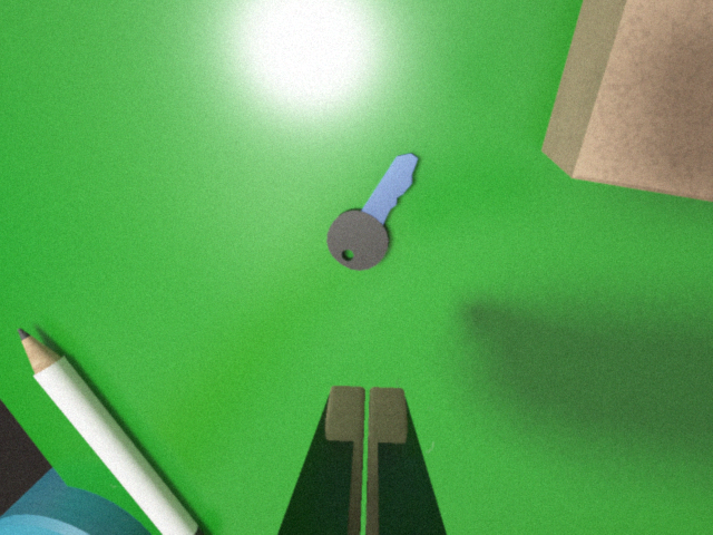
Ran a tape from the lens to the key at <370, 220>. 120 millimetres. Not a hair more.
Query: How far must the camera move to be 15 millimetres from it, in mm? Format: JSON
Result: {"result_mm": 105}
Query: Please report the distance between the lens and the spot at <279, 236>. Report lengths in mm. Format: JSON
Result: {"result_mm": 130}
